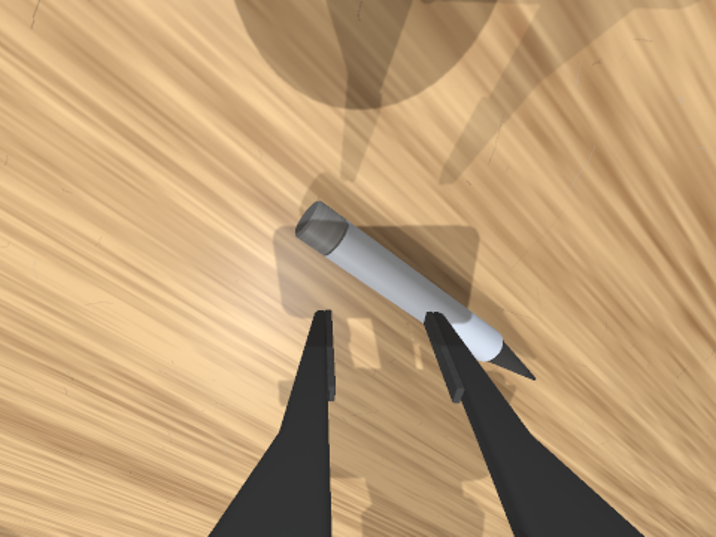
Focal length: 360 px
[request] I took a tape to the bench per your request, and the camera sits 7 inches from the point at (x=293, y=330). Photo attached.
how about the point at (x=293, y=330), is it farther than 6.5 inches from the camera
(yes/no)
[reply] Yes.
